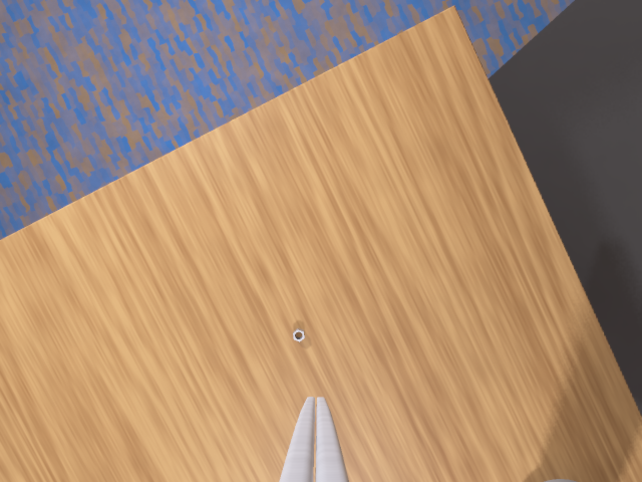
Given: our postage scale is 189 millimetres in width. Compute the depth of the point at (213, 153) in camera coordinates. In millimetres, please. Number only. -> 268
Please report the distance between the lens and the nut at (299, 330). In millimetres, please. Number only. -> 269
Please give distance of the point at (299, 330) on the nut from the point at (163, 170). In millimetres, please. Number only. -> 185
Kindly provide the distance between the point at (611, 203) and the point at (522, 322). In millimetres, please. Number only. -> 422
